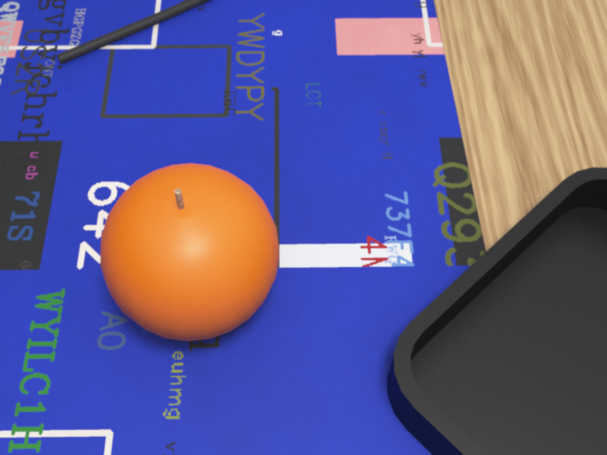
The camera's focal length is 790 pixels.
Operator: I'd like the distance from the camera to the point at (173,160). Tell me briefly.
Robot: Estimated at 38.6cm.
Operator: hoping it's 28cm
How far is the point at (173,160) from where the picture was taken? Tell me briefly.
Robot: It's 38.6cm away.
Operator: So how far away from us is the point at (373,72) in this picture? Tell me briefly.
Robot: Roughly 41.8cm from the viewpoint.
